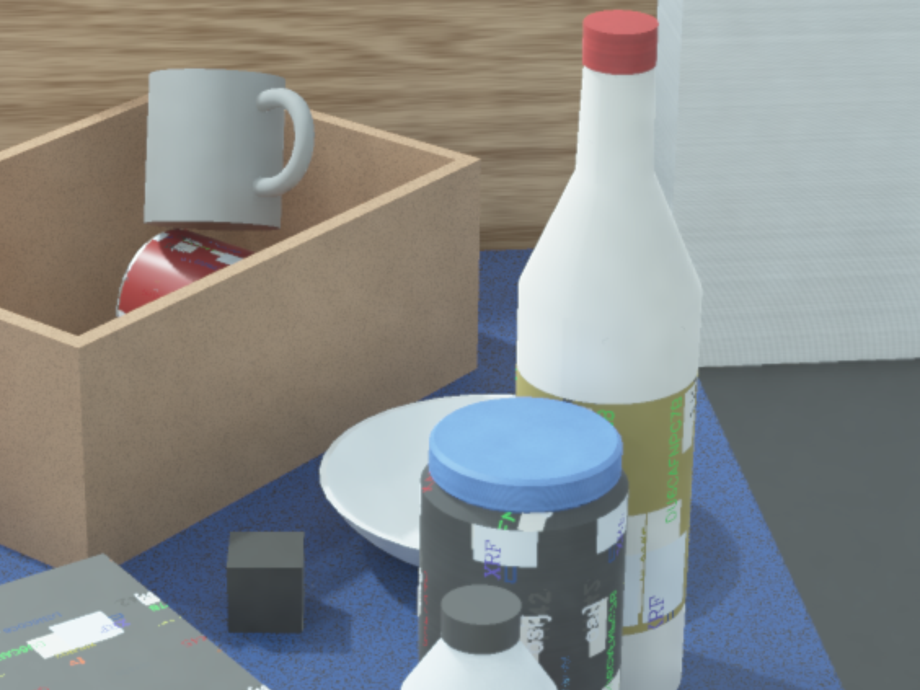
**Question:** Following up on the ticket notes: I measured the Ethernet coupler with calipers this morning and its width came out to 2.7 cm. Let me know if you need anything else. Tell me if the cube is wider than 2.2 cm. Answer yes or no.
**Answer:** Yes.

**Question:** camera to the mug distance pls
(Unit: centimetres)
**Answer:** 152.7

